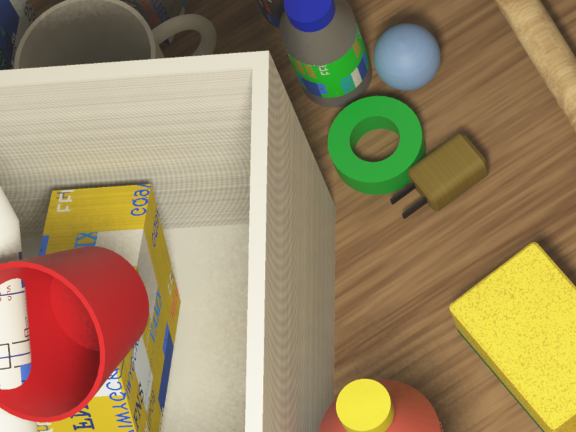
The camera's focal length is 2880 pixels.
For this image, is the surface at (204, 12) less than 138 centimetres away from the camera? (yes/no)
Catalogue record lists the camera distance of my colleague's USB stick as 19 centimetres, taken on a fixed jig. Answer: No.
